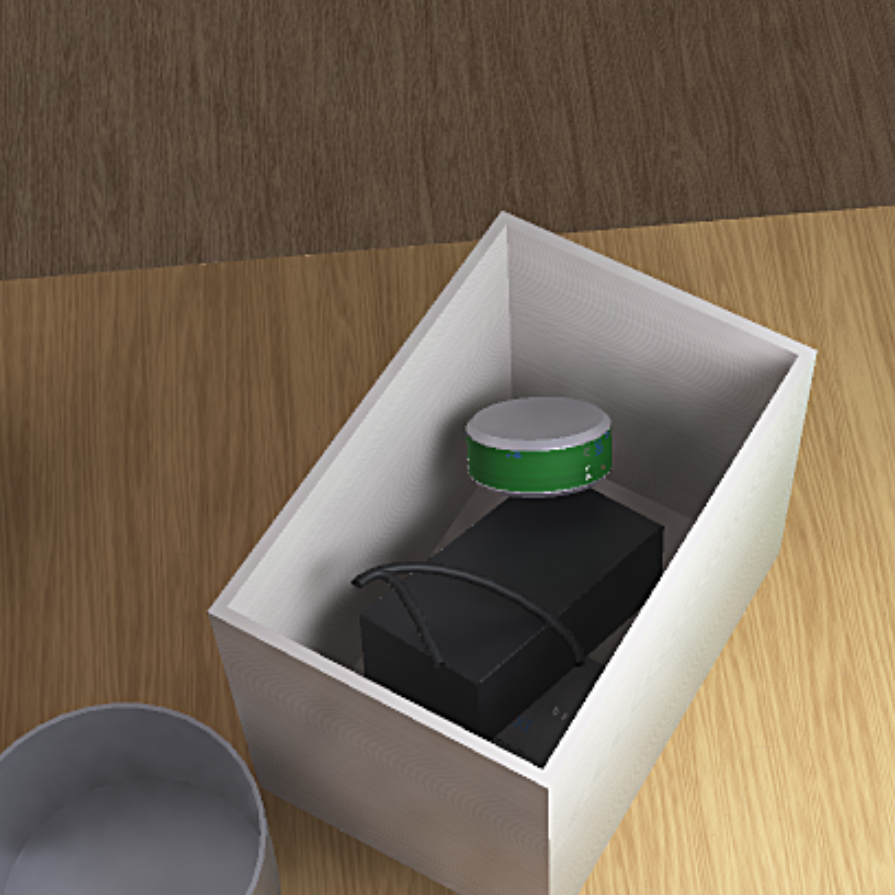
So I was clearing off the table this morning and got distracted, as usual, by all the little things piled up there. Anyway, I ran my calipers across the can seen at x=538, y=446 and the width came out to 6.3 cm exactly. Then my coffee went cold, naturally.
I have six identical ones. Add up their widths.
37.8 cm
